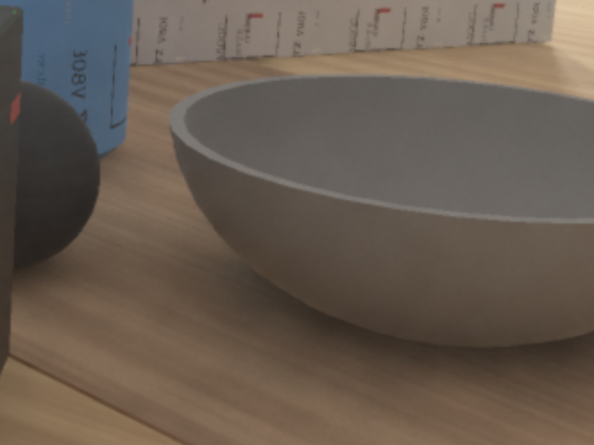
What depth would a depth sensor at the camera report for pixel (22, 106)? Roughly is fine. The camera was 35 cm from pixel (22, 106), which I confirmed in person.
35 cm.

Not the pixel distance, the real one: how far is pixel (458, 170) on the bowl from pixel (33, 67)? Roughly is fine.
Roughly 10 cm.

